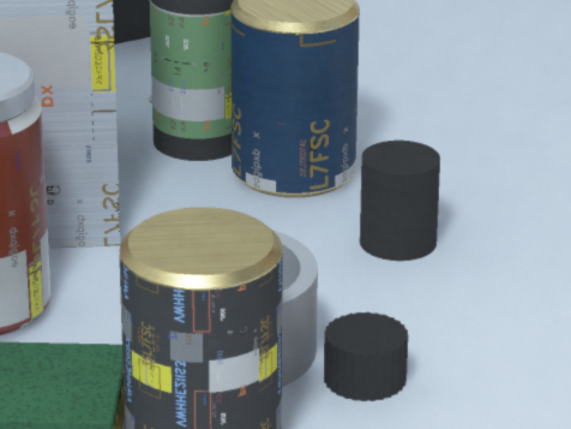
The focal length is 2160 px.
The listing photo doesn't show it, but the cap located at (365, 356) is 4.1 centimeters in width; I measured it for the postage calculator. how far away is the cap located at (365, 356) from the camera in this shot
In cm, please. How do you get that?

Real span ~ 4.1 cm (your figure)
Edge pixels: (324, 356), (407, 356)
Span in pixels = 407 - 324 = 83 px
Distance from the camera = focal length * real span / span in pixels = 2160 * 4.1 / 83 = 106.7 cm
